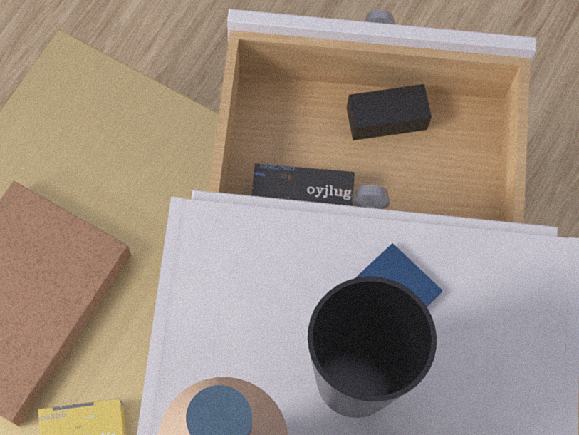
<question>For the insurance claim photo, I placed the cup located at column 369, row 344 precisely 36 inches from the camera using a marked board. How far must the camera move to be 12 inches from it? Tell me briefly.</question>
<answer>It works out to 24 inches.</answer>
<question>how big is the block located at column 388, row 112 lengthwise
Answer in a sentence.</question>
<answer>The true length of the block located at column 388, row 112, not its pixel size, is 3.5 inches.</answer>
